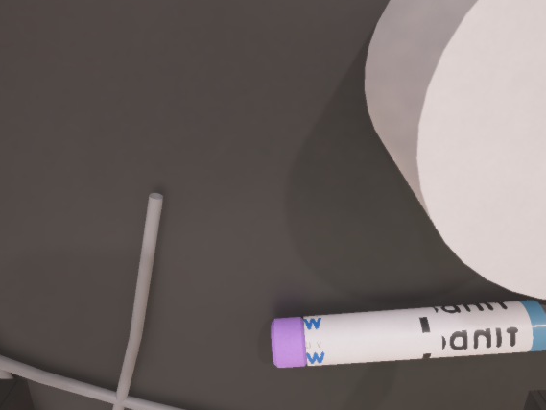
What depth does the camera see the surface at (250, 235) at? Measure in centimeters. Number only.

13.6

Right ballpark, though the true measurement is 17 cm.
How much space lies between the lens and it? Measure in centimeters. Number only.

17

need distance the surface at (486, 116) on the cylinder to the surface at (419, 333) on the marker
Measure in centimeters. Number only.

10.1

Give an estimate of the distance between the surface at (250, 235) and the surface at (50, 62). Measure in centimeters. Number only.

8.4

